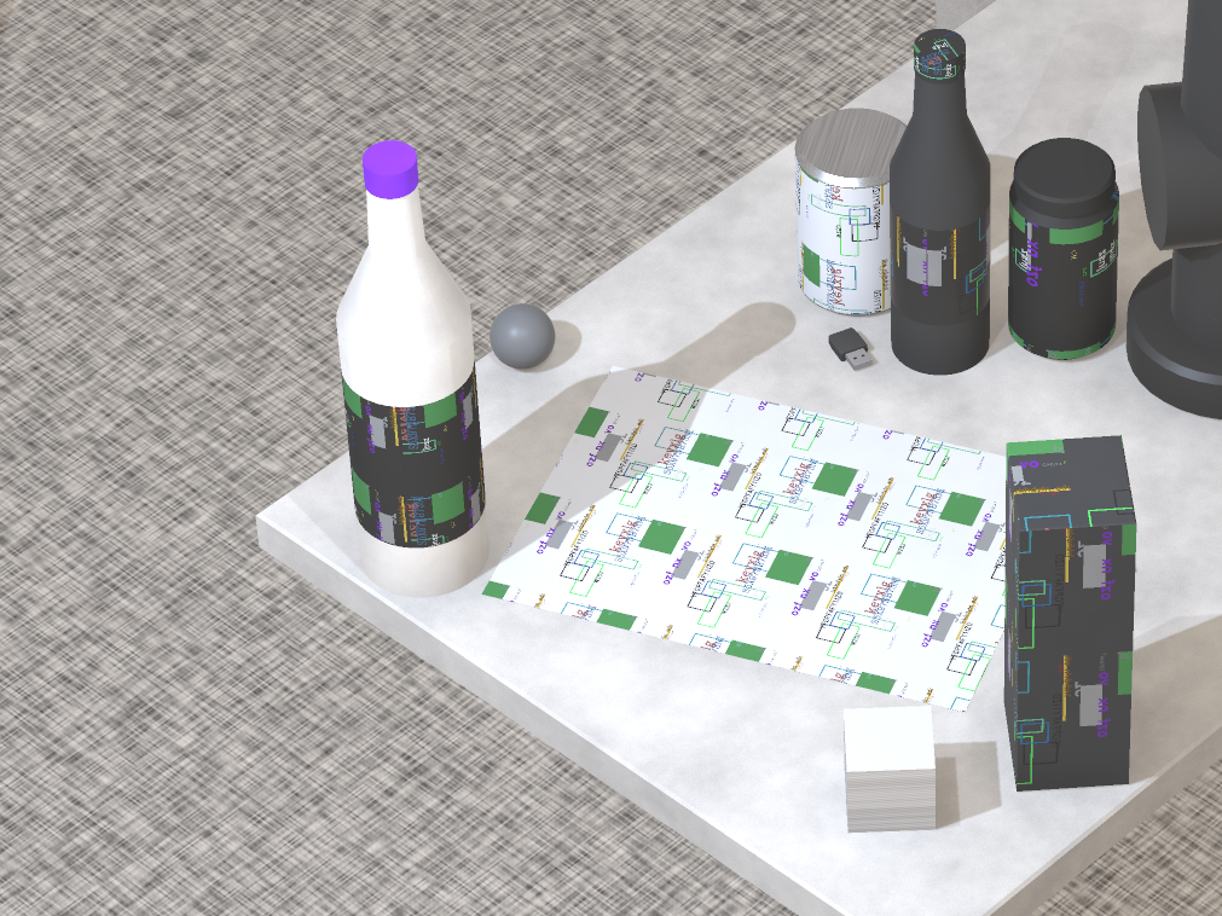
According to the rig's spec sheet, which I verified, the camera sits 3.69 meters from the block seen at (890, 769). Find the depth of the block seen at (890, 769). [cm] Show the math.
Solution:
Distance from the camera = 369.0 cm, as given
No estimate is needed, so the answer is 369.0 cm.
